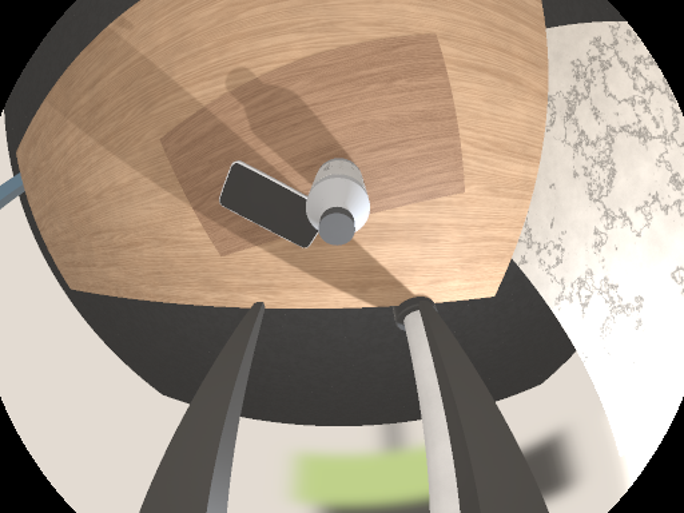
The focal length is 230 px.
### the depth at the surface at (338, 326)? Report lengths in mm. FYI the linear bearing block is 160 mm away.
About 1592 mm.

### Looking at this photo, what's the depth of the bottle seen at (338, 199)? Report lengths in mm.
About 194 mm.

